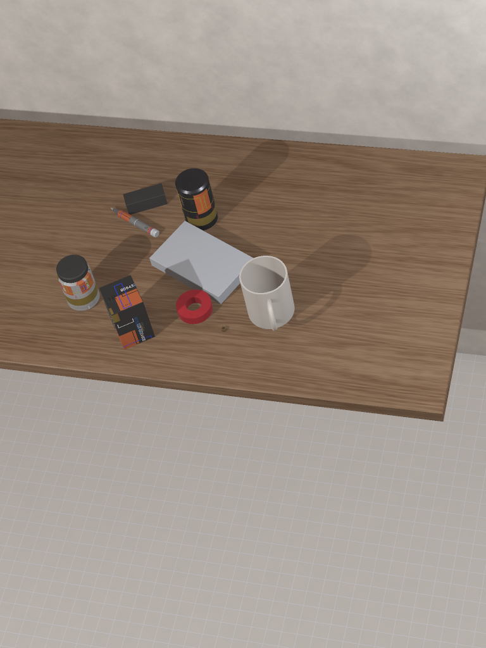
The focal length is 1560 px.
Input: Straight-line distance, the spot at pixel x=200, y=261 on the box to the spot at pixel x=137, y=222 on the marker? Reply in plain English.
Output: They're about 0.18 m apart.
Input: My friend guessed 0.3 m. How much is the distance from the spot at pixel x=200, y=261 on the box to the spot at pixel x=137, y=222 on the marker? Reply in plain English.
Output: They're about 0.18 m apart.
